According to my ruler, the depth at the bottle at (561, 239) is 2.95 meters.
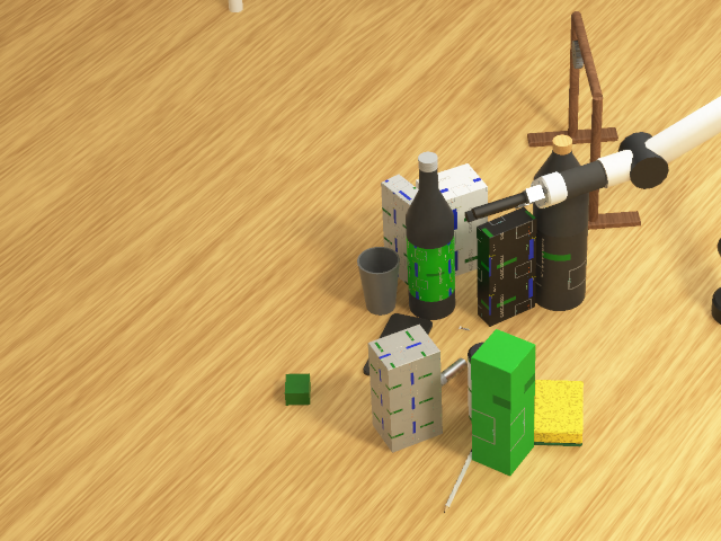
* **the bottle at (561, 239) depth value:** 2.95 meters
